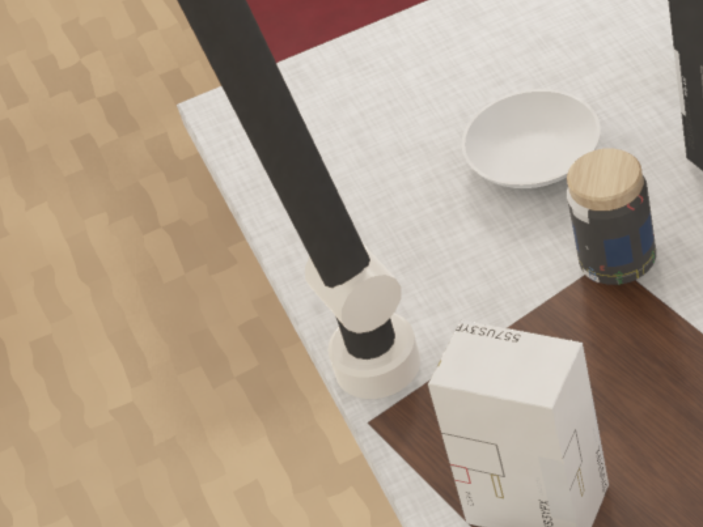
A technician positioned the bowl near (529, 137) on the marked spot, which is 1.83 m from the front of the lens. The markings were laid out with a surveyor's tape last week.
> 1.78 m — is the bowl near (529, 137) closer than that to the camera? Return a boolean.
false
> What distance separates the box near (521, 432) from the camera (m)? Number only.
1.41
